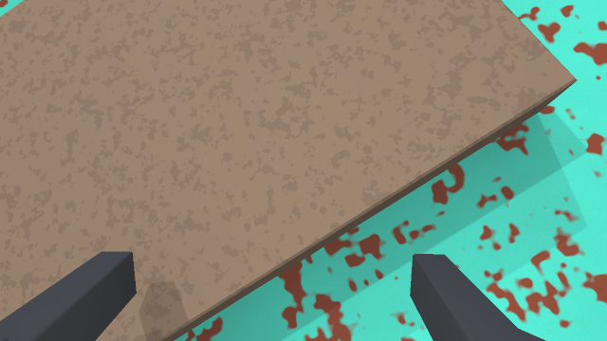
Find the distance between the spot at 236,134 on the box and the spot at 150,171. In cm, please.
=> The distance is about 3.4 centimetres.
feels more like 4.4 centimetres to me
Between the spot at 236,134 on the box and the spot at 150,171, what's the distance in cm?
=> Just about 3.4 centimetres.
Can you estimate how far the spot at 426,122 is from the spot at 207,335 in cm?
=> Straight line: 11.2 centimetres.
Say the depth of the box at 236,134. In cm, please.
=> It's 12.4 centimetres away.
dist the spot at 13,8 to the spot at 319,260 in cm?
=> That's roughly 16.8 centimetres.
